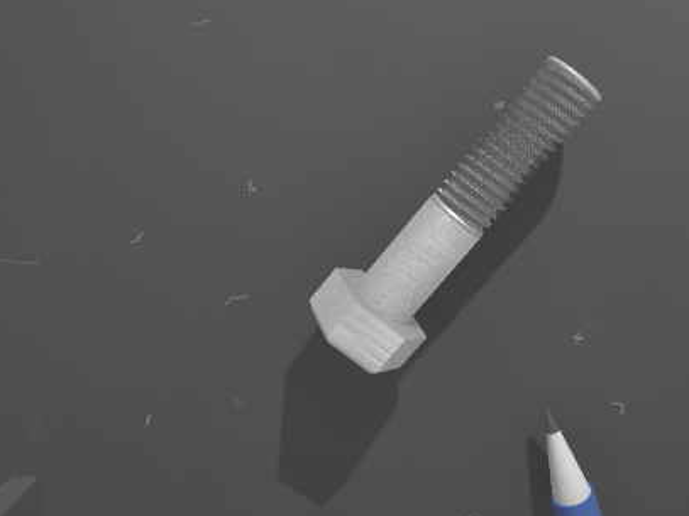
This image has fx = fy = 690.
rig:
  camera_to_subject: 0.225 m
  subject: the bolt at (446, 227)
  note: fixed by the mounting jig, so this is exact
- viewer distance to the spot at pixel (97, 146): 0.255 m
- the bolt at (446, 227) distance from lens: 0.225 m
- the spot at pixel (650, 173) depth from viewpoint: 0.243 m
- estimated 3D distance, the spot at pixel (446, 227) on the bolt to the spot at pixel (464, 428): 0.095 m
